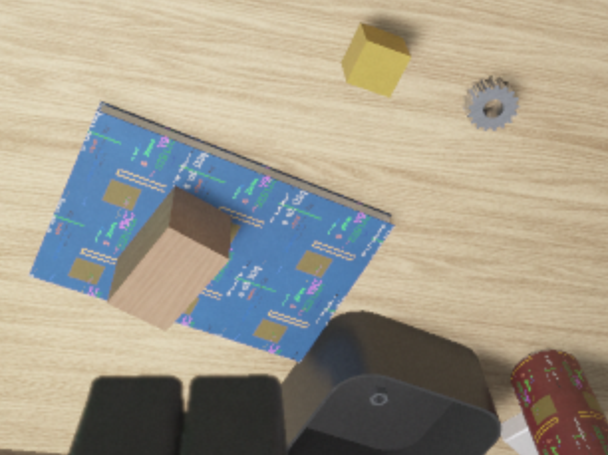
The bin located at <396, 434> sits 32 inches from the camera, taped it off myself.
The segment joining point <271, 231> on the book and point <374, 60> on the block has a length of 7 inches.
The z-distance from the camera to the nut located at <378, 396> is 30 inches.
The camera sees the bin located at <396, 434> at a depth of 32 inches.
